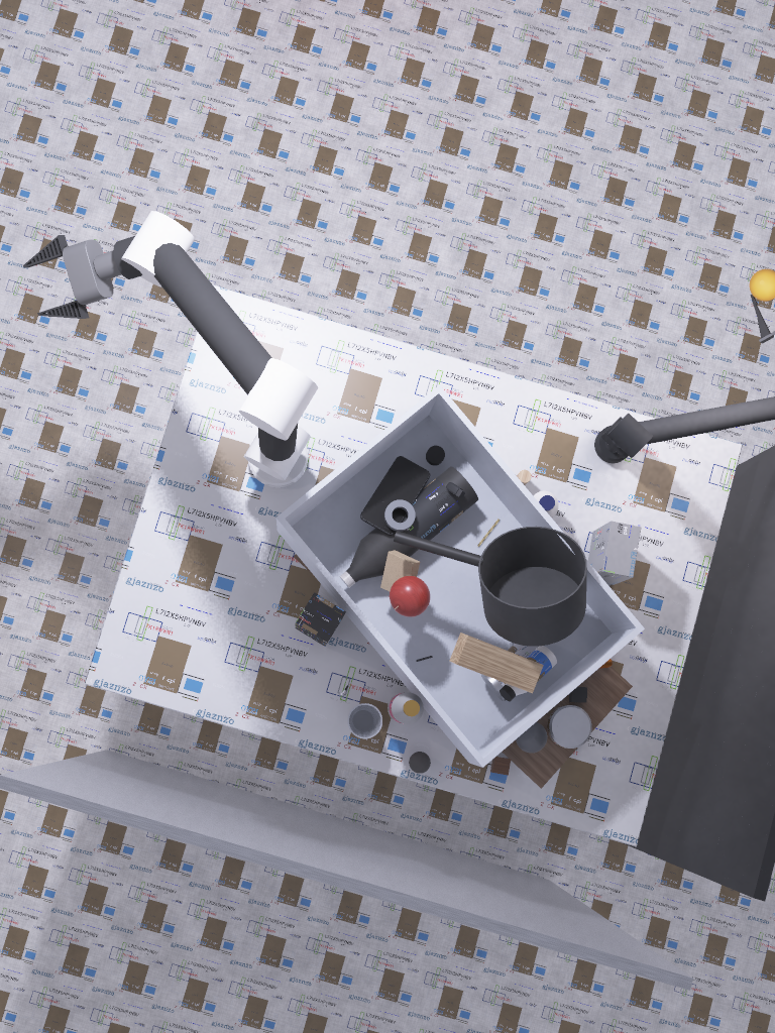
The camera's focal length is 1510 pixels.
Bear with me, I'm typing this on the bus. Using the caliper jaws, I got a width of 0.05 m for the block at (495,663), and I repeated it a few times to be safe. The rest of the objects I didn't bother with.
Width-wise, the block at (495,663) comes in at 0.05 m.
